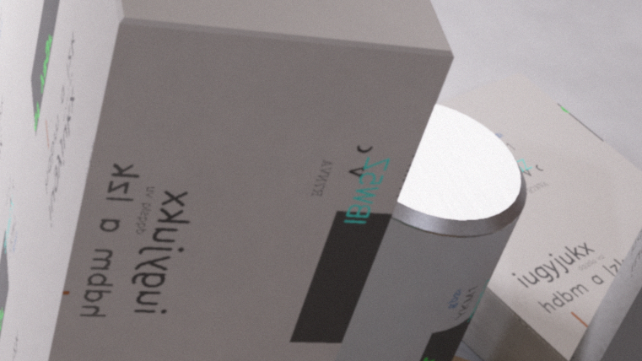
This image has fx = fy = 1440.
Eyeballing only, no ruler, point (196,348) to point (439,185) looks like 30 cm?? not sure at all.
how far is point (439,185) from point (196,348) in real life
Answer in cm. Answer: 22
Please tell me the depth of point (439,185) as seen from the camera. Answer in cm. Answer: 51.3
